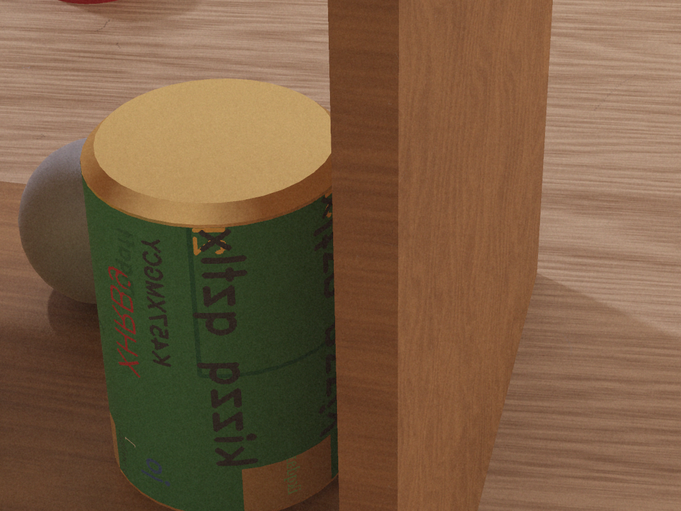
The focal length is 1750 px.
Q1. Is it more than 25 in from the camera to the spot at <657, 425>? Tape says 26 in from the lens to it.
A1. Yep

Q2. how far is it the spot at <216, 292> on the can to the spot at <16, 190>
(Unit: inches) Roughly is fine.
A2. 10

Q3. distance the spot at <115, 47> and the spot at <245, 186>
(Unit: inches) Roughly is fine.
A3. 16

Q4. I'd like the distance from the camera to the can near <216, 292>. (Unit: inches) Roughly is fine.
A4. 21

